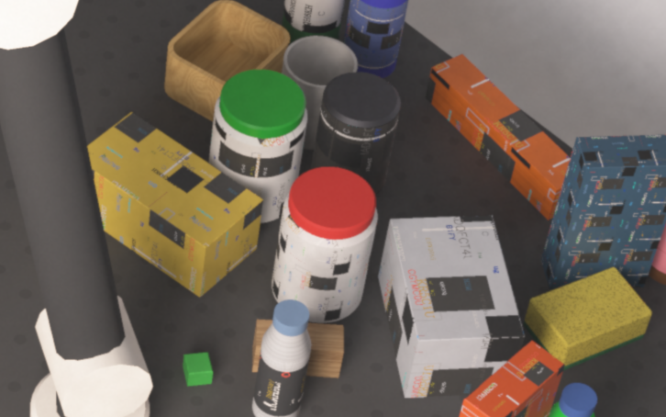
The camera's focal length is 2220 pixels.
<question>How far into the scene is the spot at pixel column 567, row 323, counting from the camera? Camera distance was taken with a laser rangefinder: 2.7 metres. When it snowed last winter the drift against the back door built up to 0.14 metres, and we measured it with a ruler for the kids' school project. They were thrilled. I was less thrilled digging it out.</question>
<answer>2.7 metres</answer>
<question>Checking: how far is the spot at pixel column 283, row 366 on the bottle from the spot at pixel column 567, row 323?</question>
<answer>0.39 metres</answer>
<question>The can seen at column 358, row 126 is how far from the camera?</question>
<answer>2.76 metres</answer>
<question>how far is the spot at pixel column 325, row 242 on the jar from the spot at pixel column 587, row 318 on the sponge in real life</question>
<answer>0.35 metres</answer>
